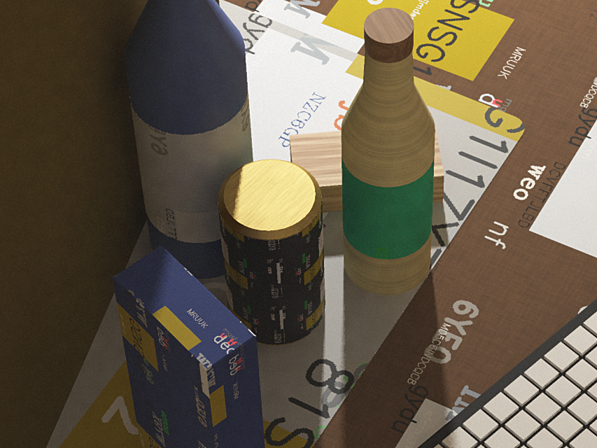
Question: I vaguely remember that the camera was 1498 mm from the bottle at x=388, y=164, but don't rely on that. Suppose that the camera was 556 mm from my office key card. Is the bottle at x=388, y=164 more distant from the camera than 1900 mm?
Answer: no

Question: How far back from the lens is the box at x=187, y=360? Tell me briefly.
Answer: 1133 mm.

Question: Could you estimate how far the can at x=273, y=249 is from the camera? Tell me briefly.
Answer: Around 1259 mm.

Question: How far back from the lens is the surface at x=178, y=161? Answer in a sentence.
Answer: The surface at x=178, y=161 sits about 1285 mm away.

